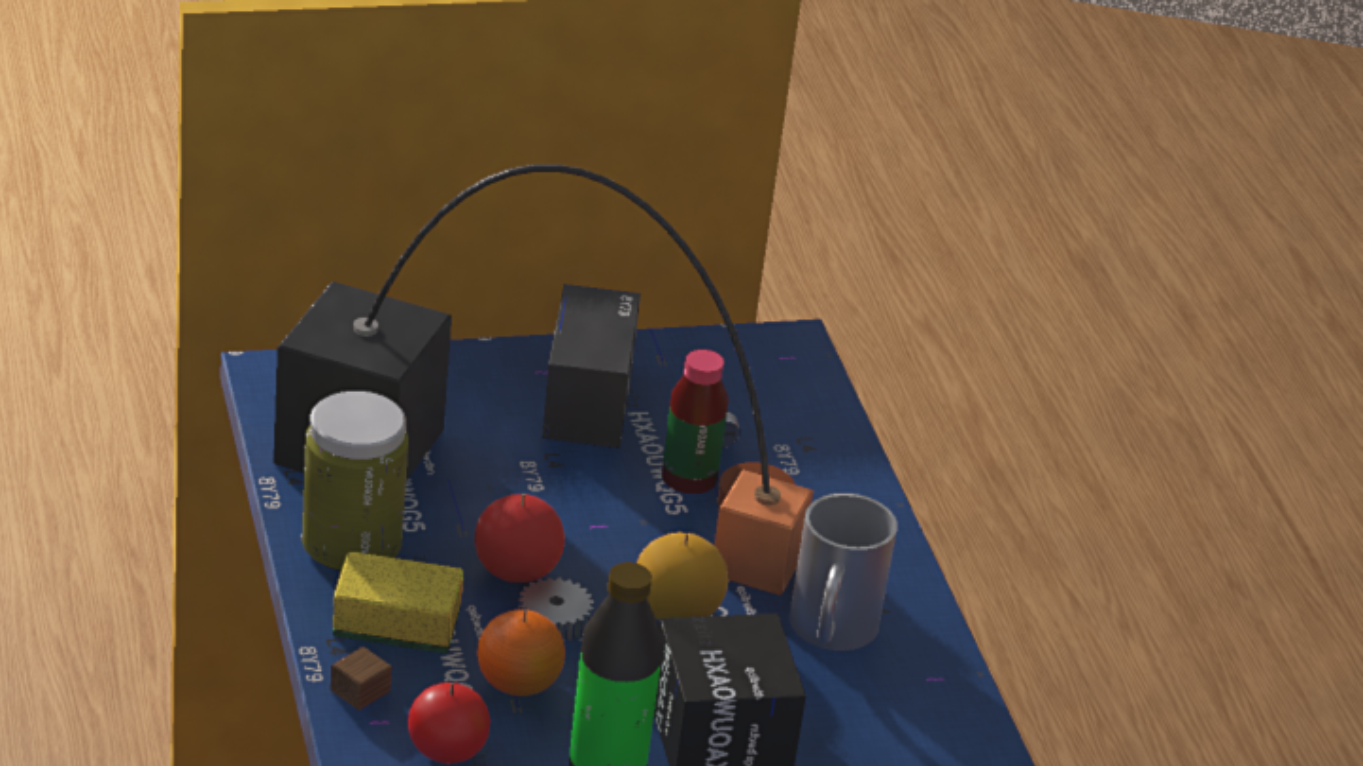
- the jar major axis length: 0.4 feet.
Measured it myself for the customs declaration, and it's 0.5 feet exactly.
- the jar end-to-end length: 0.5 feet.
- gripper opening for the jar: 0.3 feet.
